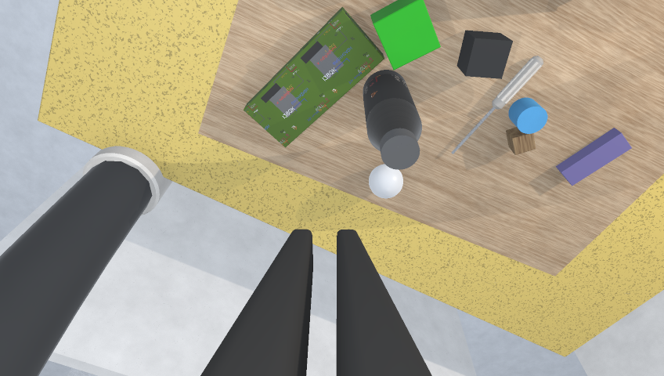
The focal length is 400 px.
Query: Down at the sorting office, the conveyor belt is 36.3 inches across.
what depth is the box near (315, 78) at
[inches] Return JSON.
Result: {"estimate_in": 15.9}
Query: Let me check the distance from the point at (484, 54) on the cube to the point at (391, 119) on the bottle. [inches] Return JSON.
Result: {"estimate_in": 4.9}
